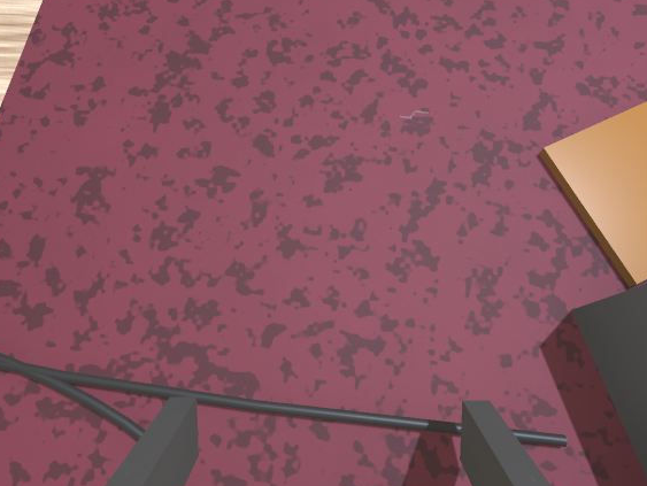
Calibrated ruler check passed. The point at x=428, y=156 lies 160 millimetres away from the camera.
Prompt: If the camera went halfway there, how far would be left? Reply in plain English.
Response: It works out to 80 millimetres.

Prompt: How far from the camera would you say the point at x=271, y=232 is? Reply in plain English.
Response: The camera is 153 millimetres from the point at x=271, y=232.

